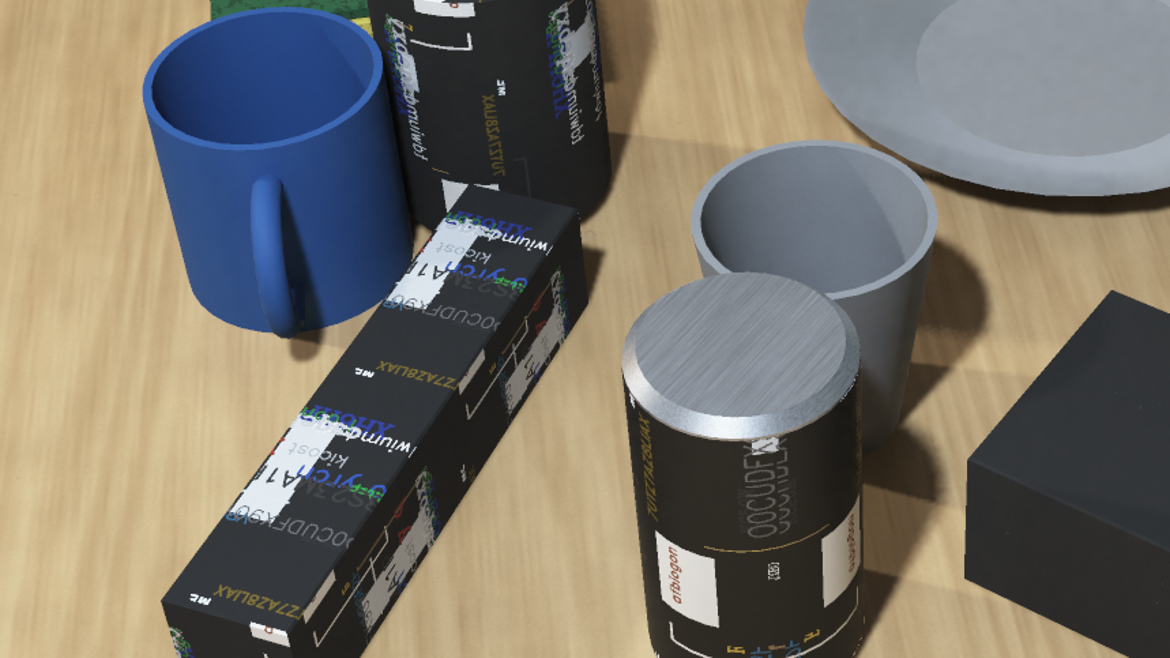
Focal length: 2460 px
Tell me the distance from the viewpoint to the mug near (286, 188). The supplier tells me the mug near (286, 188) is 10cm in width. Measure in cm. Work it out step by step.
Physical span = 10.0 cm (from the question)
Opposite edges: (167, 199), (395, 142)
Apparent span = sqrt((395 - 167)**2 + (199 - 142)**2) = 235 px
Depth = focal length * physical span / apparent span = 2460 * 10.0 / 235 = 104.7 cm
